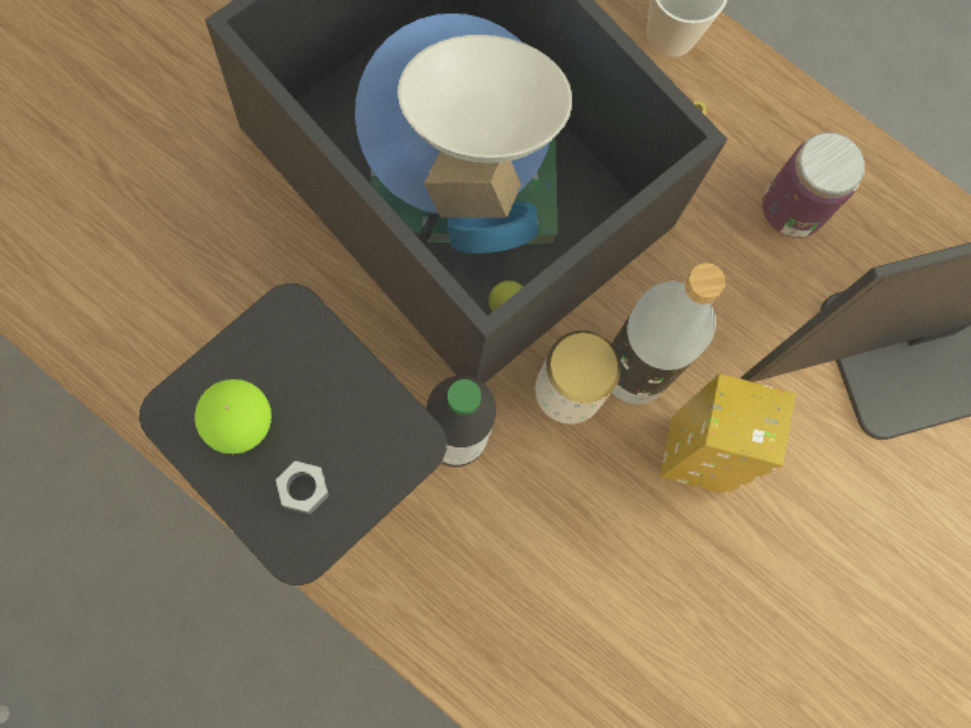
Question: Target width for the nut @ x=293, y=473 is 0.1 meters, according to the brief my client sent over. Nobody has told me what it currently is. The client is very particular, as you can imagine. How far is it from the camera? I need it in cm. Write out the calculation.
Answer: True size ≈ 4.2 cm
Opposite edges: (282, 505), (320, 470)
Apparent size = √((320 − 282)² + (505 − 470)²) = 52 px
Focal length ≈ 1110 px
Distance from the camera = focal length × true size / apparent size = 1110 × 4.2 / 52 = 89.7 cm
